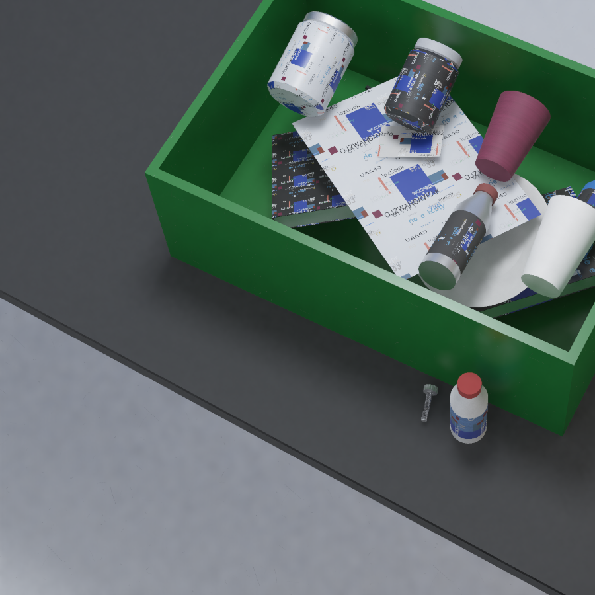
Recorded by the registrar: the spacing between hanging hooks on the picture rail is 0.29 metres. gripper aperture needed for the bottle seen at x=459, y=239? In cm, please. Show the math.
Distance from the camera ≈ 203.5 cm
Endpoints: (444, 225), (477, 245)
Span in the image = √((477 − 444)² + (245 − 225)²) = 39 px
Focal length ≈ 1630 px
Actual span = distance from the camera × span in the image / focal length = 203.5 × 39 / 1630 = 4.9 cm
